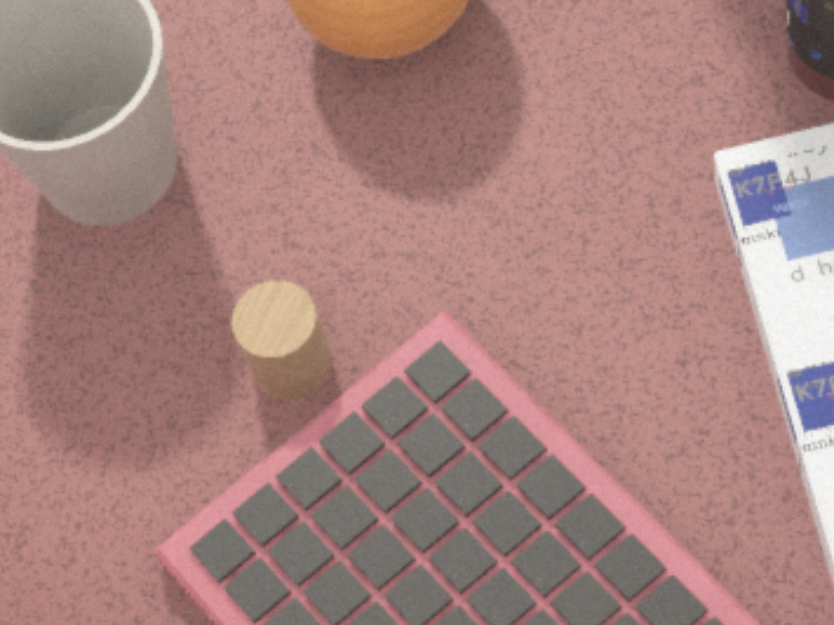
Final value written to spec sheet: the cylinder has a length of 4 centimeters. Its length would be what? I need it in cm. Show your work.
Real size = 4.0 cm (as stated)
There's nothing to calculate: the length is 4.0 cm.
